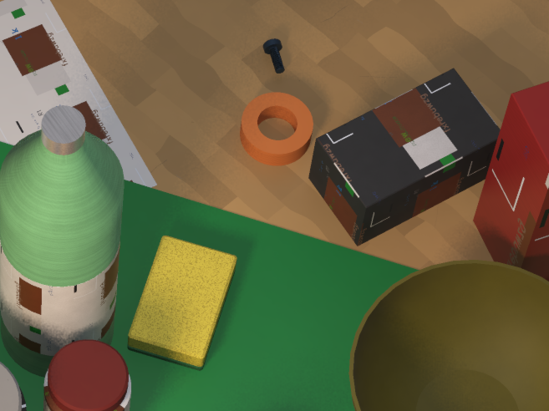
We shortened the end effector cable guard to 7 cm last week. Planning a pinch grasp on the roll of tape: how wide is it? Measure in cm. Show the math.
Depth ≈ 226.3 cm
Endpoints: (240, 124), (311, 134)
Size in the image = √((311 - 240)² + (134 - 124)²) = 72 px
Focal length ≈ 2840 px
Real size = depth × size in the image / focal length = 226.3 × 72 / 2840 = 5.7 cm
